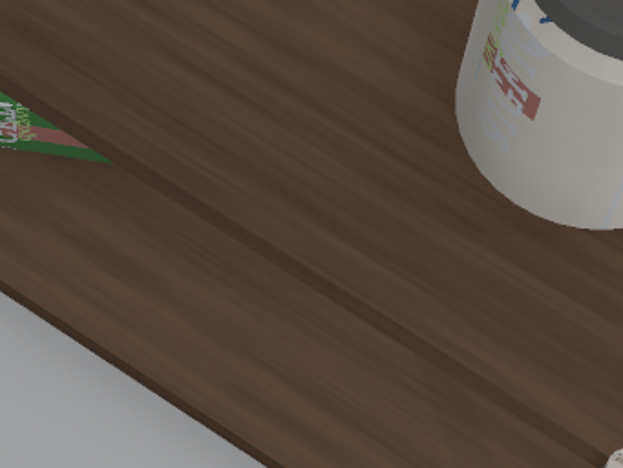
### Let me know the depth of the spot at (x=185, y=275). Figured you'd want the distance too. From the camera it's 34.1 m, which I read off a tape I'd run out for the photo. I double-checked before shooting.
About 34.1 inches, going by the photo. Is 34.1 m a typo?

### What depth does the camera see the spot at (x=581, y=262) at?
26.9 inches.

